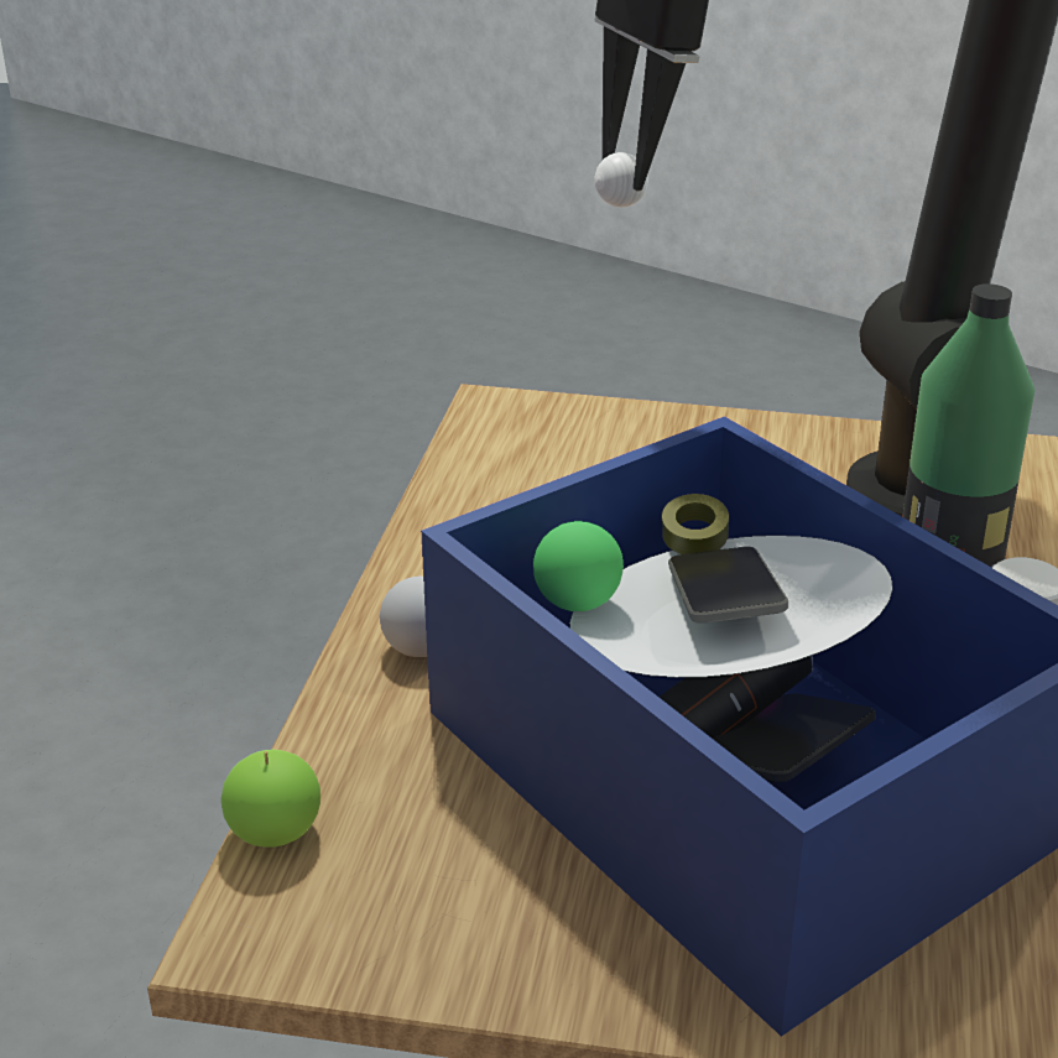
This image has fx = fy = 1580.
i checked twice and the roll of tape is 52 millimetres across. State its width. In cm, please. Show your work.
Physical span = 5.2 cm (given)
Answer: 5.2 cm
